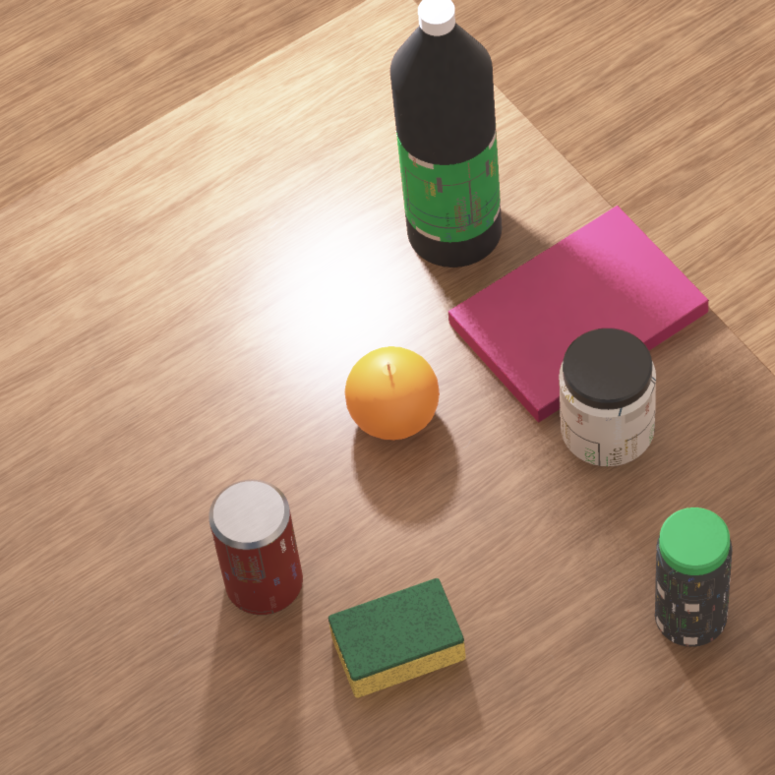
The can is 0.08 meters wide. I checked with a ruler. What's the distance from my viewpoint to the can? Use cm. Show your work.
Actual size = 8.0 cm (your figure)
Edge pixels: (217, 555), (295, 539)
Size in the image = √((295 - 217)² + (555 - 539)²) = 80 px
Focal length ≈ 2800 px
Distance = focal length × actual size / size in the image = 2800 × 8.0 / 80 = 280.0 cm
